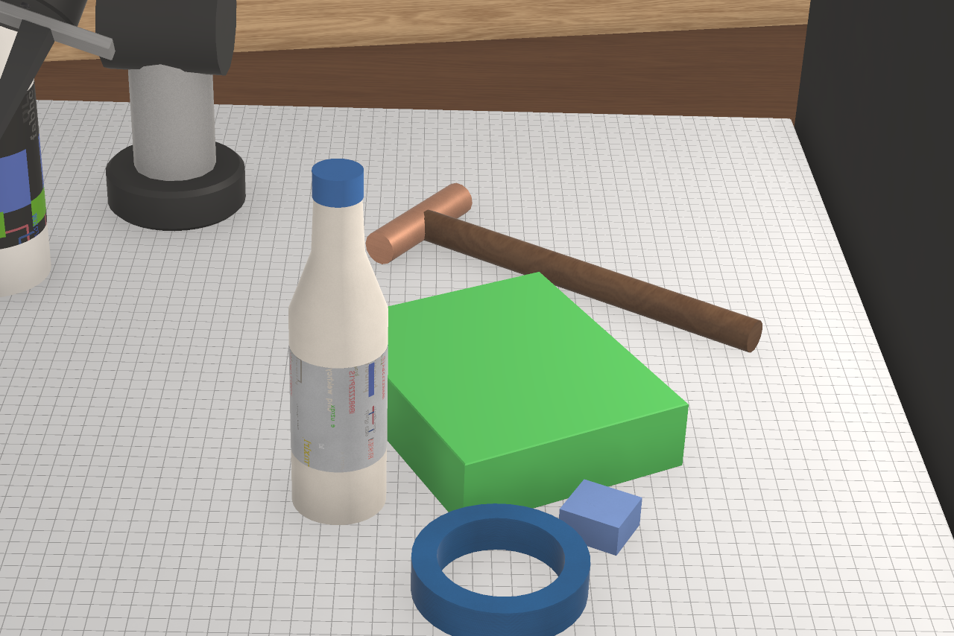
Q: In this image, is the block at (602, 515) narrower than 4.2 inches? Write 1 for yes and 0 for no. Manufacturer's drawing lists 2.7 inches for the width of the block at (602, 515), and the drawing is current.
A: 1.
